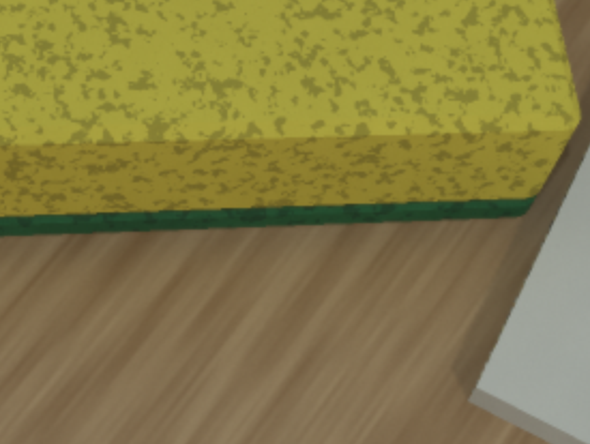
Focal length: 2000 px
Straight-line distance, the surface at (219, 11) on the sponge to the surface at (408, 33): 3 centimetres.
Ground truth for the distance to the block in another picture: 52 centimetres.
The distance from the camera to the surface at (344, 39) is 32 centimetres.
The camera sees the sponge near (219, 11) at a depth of 32 centimetres.
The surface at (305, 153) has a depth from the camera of 32 centimetres.
